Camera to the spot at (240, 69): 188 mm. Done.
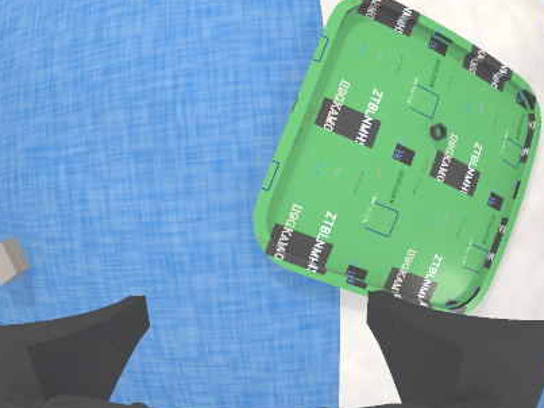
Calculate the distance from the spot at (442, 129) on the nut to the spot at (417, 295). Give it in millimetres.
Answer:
It comes to 107 mm.
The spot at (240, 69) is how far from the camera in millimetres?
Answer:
No need to estimate: it's 188 mm.
